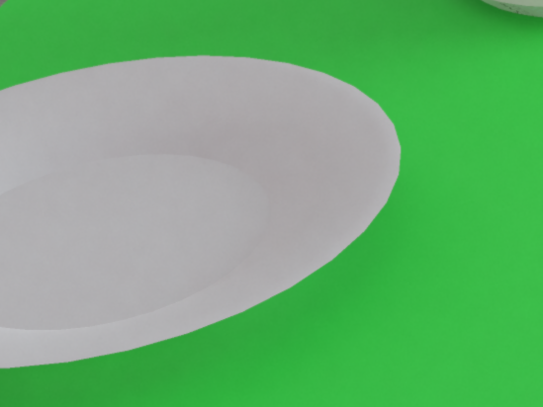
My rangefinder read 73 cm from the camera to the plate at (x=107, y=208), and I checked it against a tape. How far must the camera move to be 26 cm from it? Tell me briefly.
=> That comes to 47 cm.
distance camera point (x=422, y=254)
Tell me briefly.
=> That's 68.4 cm.
